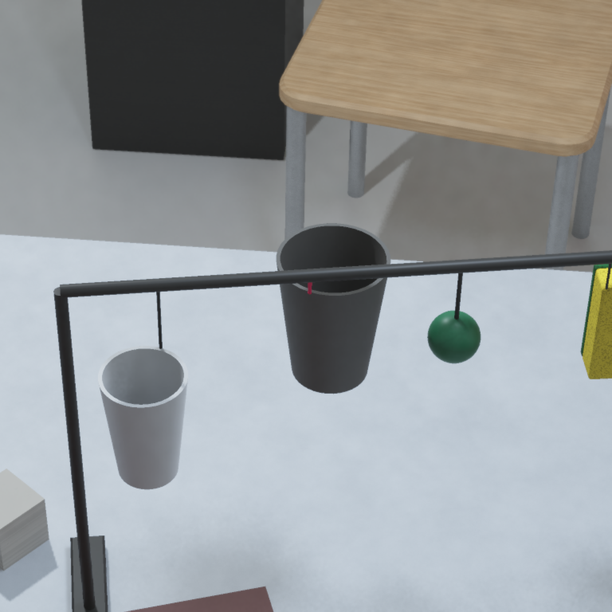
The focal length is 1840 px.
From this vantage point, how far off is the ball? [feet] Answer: 4.5 feet
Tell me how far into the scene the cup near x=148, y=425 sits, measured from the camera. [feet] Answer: 4.4 feet
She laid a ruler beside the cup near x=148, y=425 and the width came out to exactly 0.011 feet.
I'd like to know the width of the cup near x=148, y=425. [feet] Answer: I think there's been a mix-up: it looks like 0.2 feet, not 0.011 feet.
